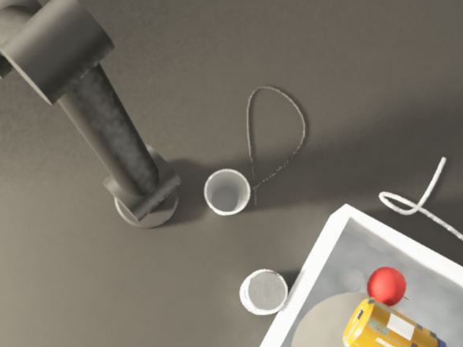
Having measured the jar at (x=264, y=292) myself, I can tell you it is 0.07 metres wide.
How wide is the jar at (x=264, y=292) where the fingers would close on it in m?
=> 0.07 metres
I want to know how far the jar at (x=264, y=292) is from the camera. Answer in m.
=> about 1.47 metres
